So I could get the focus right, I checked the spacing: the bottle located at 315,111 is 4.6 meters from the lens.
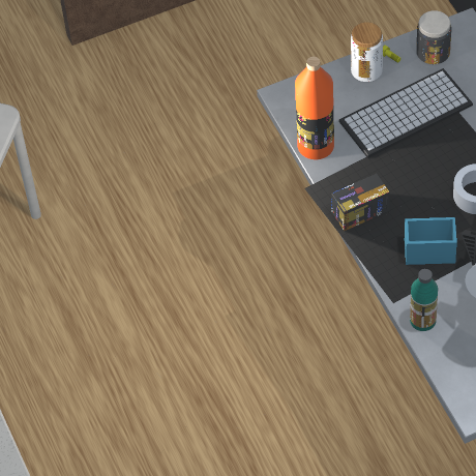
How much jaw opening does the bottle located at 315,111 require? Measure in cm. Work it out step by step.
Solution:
Depth ~ 460.0 cm (as stated)
Edges: (295, 108), (332, 107)
Size in the image = sqrt((332 - 295)**2 + (108 - 107)**2) = 37 px
Focal length ~ 2000 px
Real size = depth * size in the image / focal length = 460.0 * 37 / 2000 = 8.5 cm
